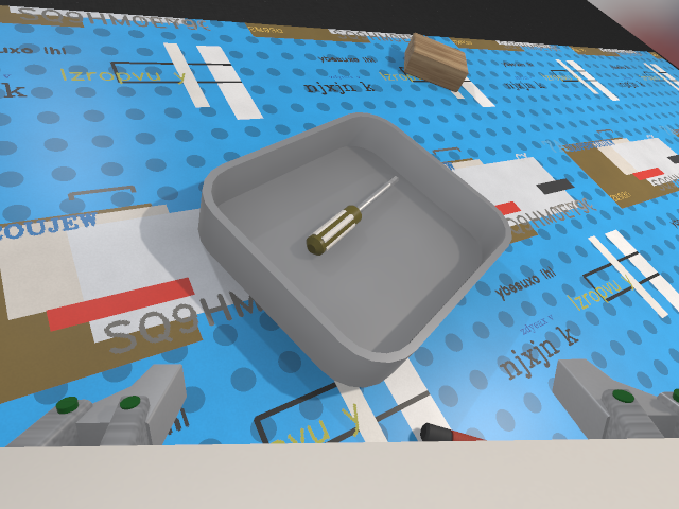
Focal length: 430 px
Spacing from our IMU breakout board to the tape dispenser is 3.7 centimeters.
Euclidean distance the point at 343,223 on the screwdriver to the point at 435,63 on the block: 23 centimeters
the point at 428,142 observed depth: 33 centimeters
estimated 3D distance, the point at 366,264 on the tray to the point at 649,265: 24 centimeters
